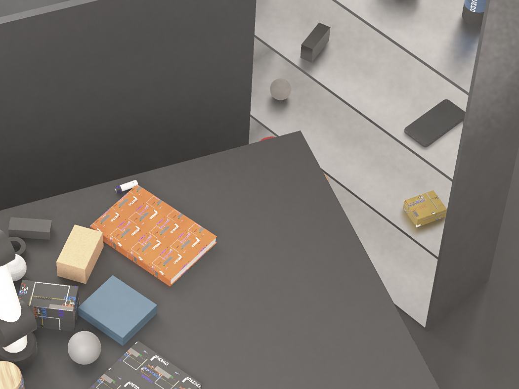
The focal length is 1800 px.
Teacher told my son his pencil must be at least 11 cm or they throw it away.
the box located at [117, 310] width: 13 cm
